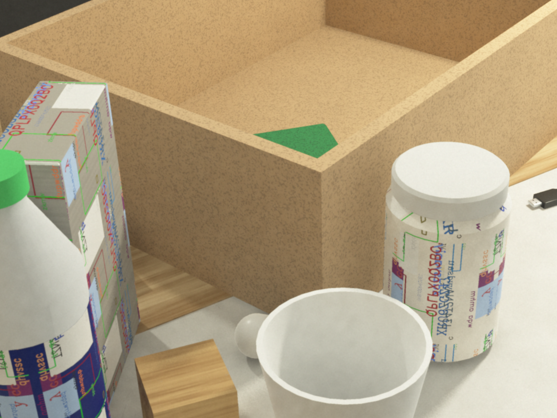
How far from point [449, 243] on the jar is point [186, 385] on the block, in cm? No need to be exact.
16 centimetres
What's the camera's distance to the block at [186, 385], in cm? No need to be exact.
52 centimetres
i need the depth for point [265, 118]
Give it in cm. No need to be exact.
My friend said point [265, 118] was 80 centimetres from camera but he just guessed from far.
85 centimetres
